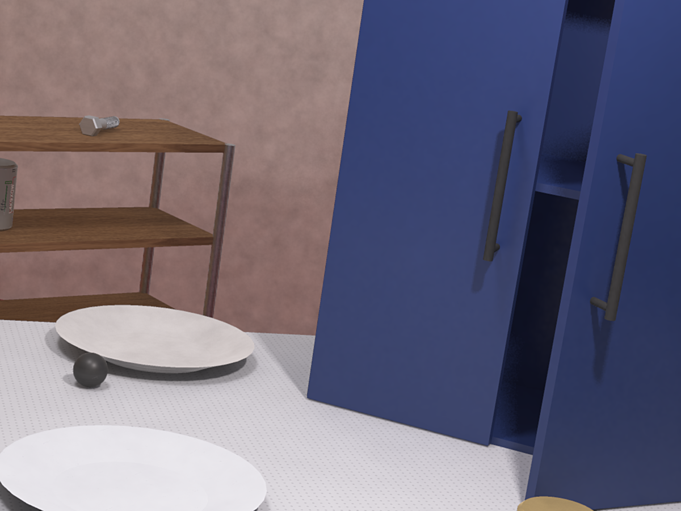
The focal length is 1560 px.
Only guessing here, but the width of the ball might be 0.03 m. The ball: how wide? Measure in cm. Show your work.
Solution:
Distance: about 177.6 cm
Edge pixels: (72, 369), (107, 369)
Apparent size = 107 - 72 = 35 px
Physical size = distance * apparent size / focal length = 177.6 * 35 / 1560 = 4.0 cm
